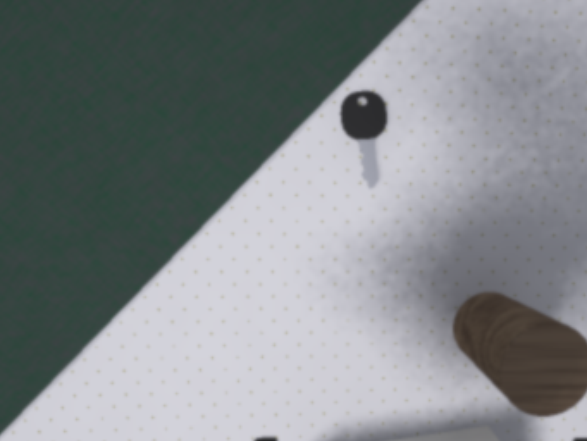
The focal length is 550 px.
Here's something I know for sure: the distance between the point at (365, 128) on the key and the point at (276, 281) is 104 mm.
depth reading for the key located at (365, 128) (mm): 327
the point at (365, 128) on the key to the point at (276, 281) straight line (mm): 104
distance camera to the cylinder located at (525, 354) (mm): 230
